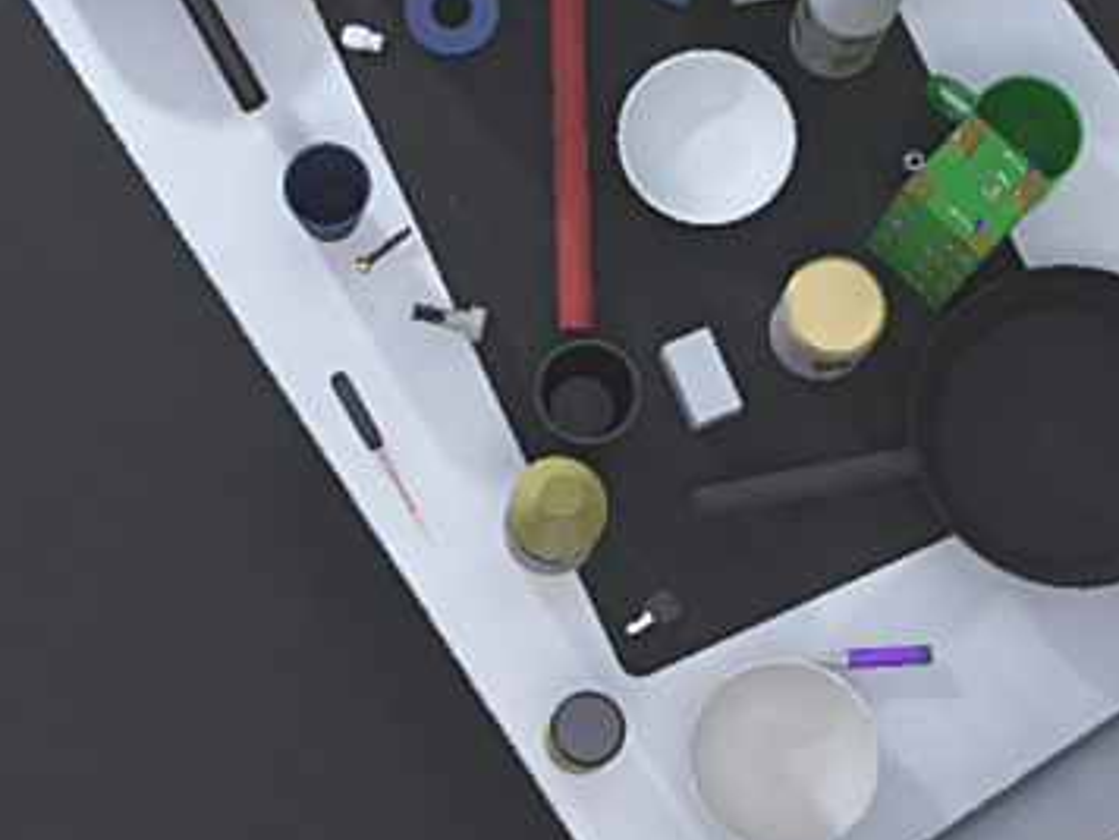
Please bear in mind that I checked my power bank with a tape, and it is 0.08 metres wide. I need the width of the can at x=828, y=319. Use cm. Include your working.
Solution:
Distance ≈ 253.7 cm
Endpoints: (788, 292), (869, 346)
Size in pixels = √((869 - 788)² + (346 - 292)²) = 97 px
Focal length ≈ 3530 px
True size = distance · size in pixels / focal length = 253.7 · 97 / 3530 = 7.0 cm
